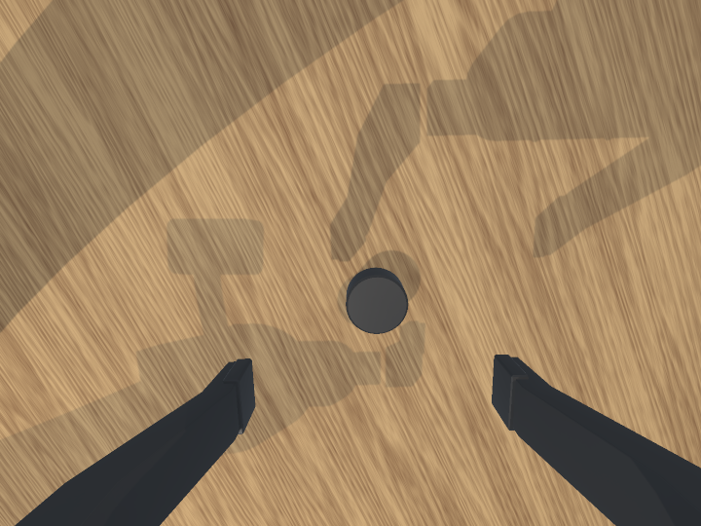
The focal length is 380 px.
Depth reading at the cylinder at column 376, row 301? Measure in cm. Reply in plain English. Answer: Close to 23 centimetres.
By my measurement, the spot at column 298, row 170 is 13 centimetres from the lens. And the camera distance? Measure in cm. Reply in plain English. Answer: 13 centimetres from the camera.
